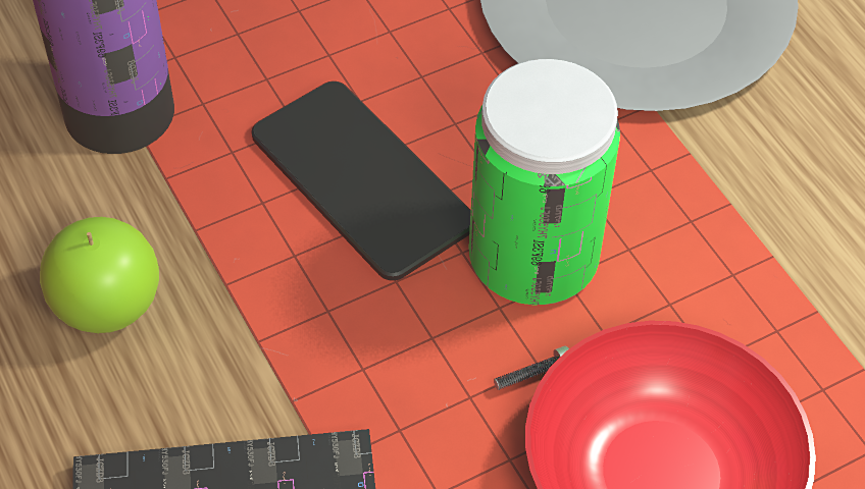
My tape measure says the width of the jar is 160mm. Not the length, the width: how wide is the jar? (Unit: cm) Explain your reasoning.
Actual size ≈ 16.0 cm (from the question)
No estimate is needed, so the answer is 16.0 cm.
